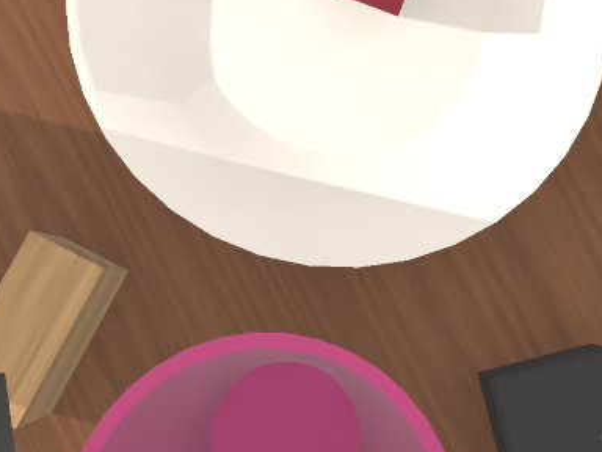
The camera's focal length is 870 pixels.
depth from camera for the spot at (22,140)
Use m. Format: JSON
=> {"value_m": 0.282}
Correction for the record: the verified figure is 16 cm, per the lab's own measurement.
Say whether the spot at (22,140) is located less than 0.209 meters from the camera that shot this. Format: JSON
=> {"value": true}
